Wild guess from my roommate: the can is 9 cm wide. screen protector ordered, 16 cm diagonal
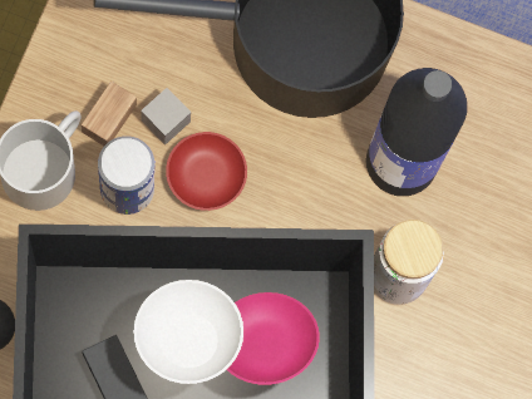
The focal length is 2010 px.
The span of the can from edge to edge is 6 cm.
